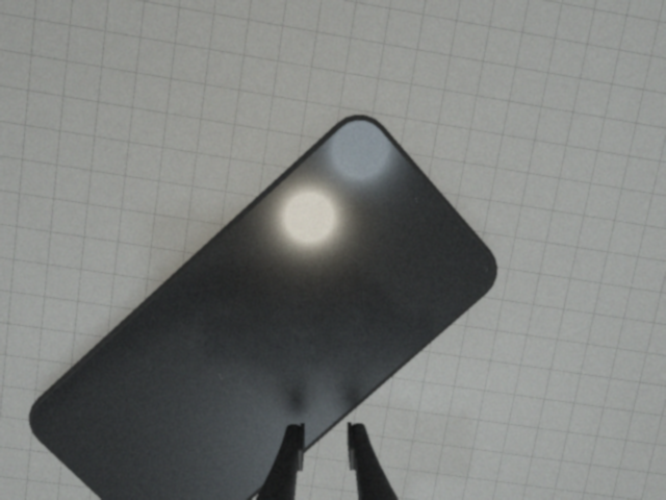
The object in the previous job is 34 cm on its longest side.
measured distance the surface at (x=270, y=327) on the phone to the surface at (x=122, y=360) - 5 cm
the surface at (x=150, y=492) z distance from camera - 15 cm
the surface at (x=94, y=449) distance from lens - 15 cm
